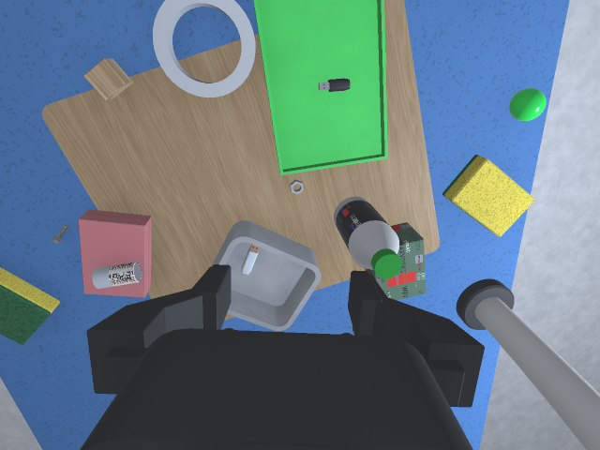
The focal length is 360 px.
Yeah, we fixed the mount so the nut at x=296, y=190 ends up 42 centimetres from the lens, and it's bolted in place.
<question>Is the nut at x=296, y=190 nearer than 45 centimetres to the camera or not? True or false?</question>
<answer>true</answer>
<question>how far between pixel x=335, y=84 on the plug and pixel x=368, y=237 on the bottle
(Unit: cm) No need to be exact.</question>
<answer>16 centimetres</answer>
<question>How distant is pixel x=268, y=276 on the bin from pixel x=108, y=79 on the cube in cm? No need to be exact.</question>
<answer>28 centimetres</answer>
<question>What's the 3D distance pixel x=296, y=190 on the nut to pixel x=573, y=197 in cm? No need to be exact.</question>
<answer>132 centimetres</answer>
